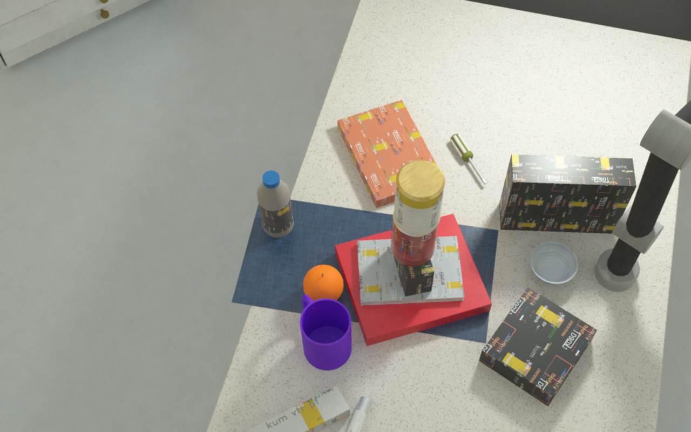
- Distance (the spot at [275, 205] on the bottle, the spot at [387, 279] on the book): 0.24m
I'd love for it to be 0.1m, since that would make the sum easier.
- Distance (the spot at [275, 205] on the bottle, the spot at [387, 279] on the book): 0.24m
